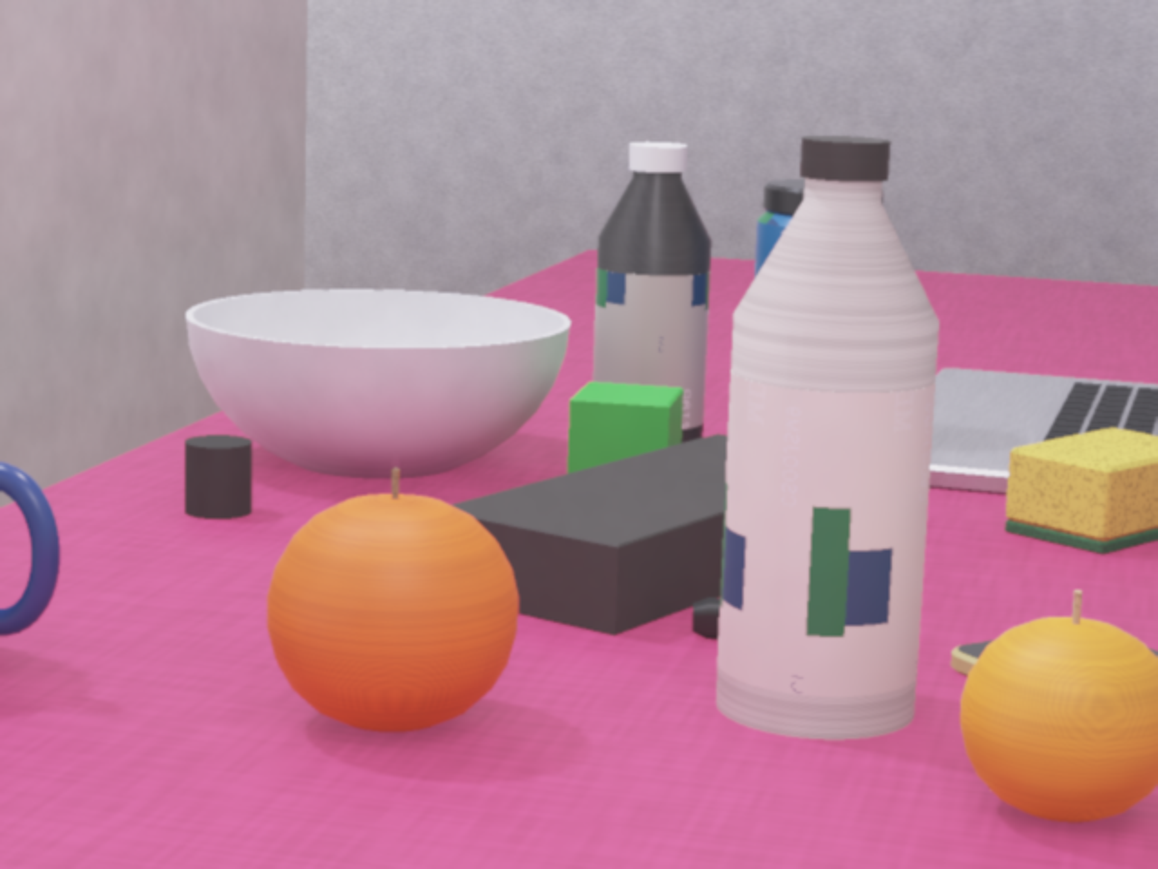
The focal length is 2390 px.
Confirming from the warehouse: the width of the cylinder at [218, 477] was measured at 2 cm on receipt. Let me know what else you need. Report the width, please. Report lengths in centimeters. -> 2 centimetres
